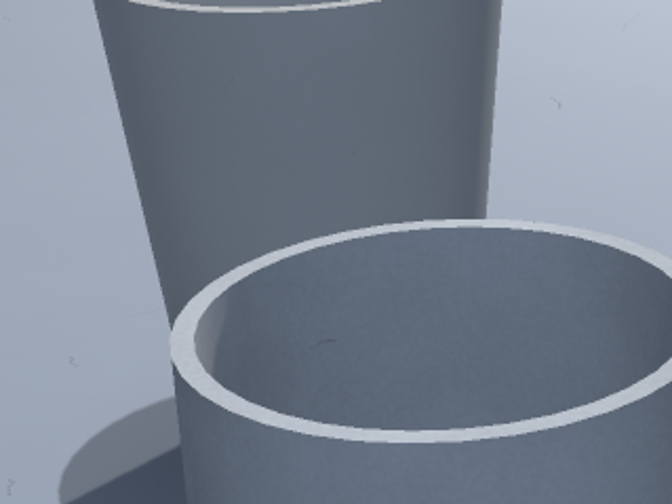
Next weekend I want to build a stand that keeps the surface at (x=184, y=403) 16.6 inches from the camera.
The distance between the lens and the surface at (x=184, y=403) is 10.6 inches.
